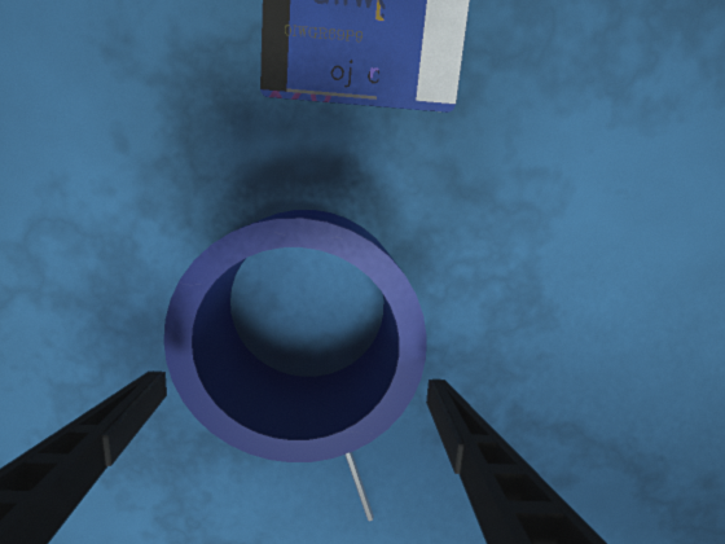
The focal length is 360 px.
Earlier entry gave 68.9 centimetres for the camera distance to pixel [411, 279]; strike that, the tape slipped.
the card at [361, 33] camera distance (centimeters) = 15
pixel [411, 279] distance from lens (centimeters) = 17.8
